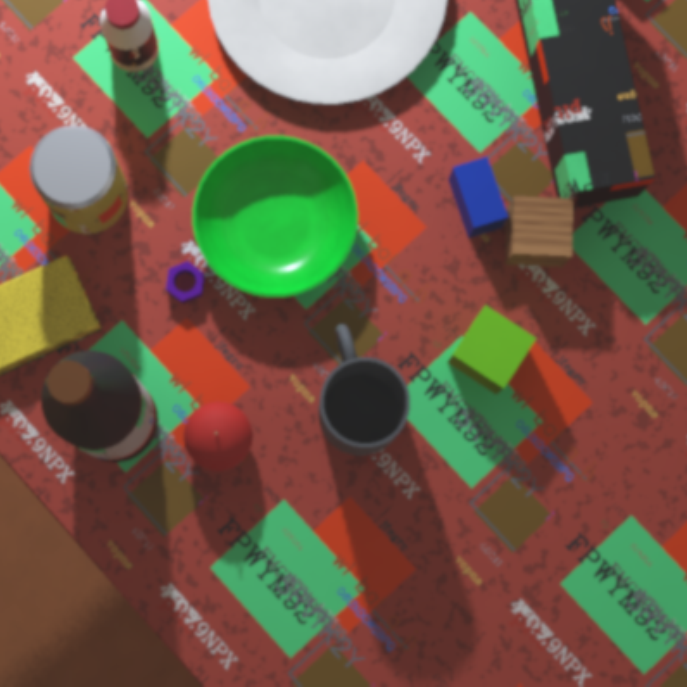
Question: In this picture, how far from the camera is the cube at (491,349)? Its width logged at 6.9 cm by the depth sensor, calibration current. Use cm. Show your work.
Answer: Actual size = 6.9 cm, as given
Opposite edges: (467, 334), (516, 366)
Apparent size = √((516 − 467)² + (366 − 334)²) = 59 px
Focal length ≈ 1570 px
Distance = focal length × actual size / apparent size = 1570 × 6.9 / 59 = 183.6 cm
